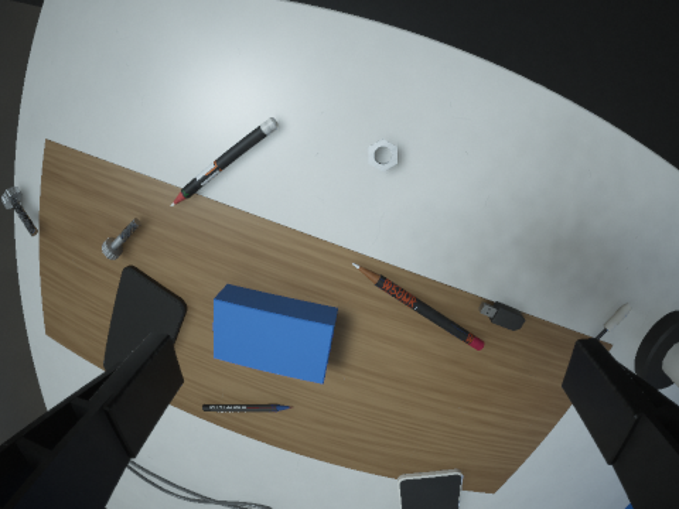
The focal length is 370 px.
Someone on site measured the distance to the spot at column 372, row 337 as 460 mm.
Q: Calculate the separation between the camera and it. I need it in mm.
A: 460 mm
